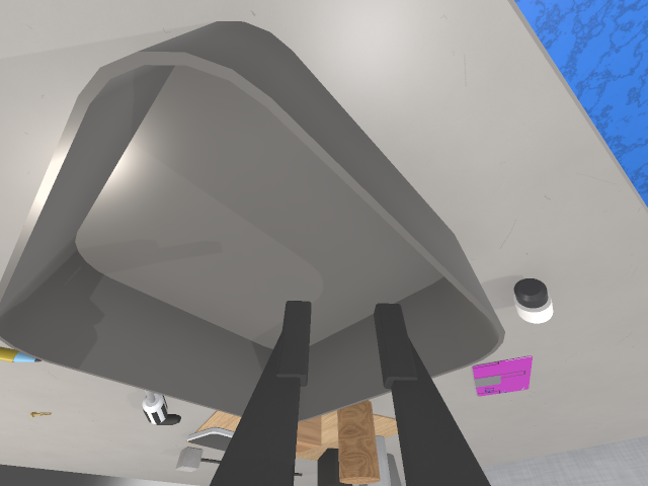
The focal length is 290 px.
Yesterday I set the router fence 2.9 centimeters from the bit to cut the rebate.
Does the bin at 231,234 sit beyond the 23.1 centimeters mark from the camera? no
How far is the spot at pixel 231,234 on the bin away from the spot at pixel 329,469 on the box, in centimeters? approximately 48 centimeters
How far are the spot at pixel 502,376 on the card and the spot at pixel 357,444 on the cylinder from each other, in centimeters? approximately 16.8 centimeters
